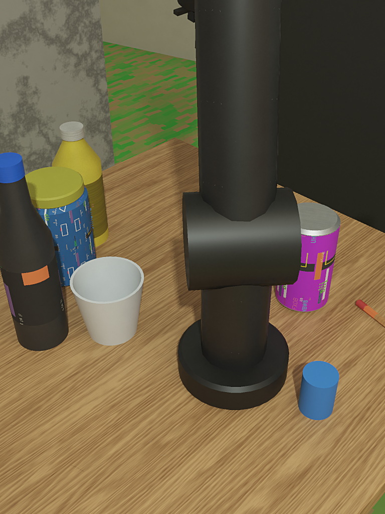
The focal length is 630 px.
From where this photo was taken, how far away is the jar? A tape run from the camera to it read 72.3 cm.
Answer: I'll go with the given 72.3 cm.
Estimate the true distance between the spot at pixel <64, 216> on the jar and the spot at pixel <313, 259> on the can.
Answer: It comes to 28.8 cm.
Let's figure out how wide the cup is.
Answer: 7.4 cm wide.
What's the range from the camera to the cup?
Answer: The camera is 73.2 cm from the cup.
